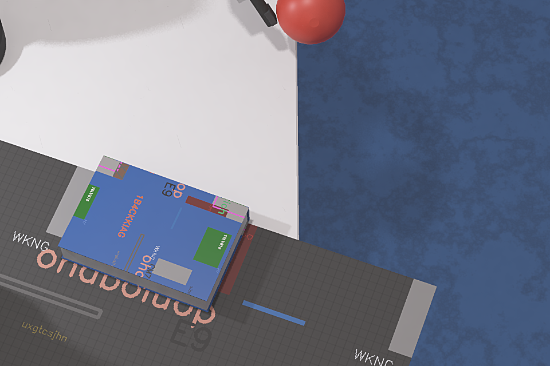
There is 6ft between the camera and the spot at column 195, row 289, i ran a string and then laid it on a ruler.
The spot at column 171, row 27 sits 7ft from the camera.
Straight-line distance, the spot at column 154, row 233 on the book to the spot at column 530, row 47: 4ft.
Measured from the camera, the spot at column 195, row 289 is 6ft away.
